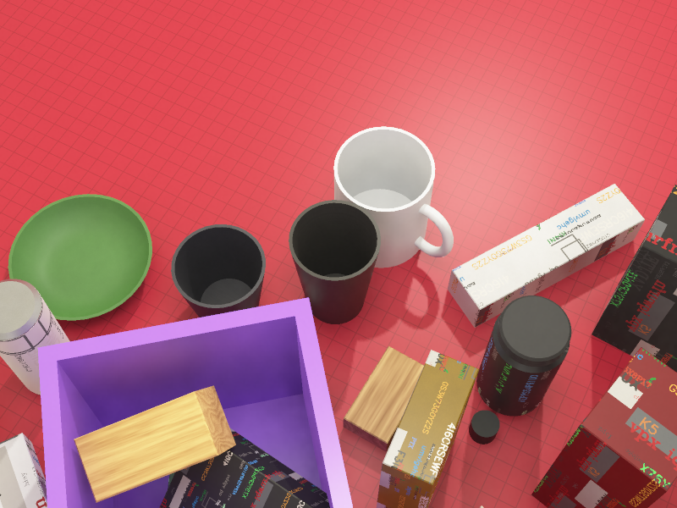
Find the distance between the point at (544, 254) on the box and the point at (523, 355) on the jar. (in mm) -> 168 mm.
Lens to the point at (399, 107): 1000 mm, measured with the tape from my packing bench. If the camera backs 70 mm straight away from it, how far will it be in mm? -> 1070 mm.
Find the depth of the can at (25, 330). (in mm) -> 741 mm.
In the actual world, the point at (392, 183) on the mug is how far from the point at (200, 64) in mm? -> 257 mm.
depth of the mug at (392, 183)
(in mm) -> 936 mm.
